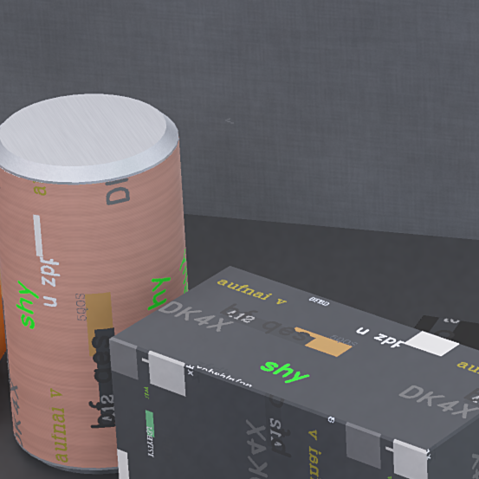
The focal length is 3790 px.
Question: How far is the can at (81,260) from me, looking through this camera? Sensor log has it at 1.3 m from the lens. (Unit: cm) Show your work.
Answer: Distance from the camera ≈ 130.0 cm (as stated)
So the depth is 130.0 cm.
